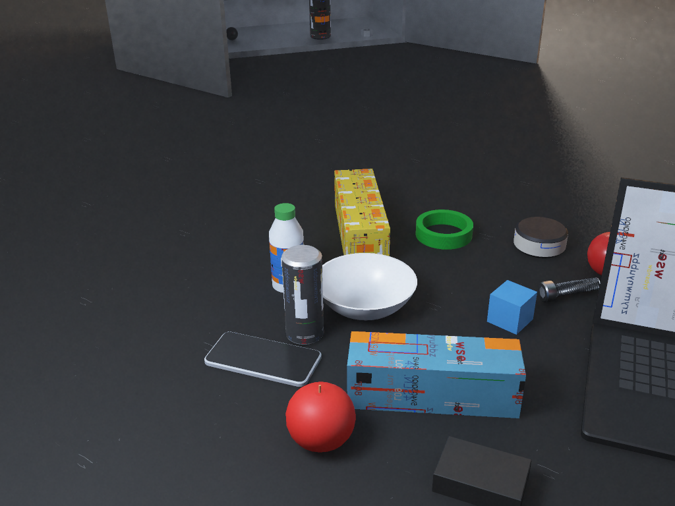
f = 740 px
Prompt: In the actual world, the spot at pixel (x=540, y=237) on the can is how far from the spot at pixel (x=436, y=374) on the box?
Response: ~423 millimeters

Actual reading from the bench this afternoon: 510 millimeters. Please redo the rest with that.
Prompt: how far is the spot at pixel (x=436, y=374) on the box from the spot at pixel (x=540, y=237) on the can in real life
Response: 510 millimeters

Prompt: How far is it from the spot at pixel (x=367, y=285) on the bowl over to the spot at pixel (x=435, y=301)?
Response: ~128 millimeters

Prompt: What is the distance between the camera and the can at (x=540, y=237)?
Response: ~1433 millimeters

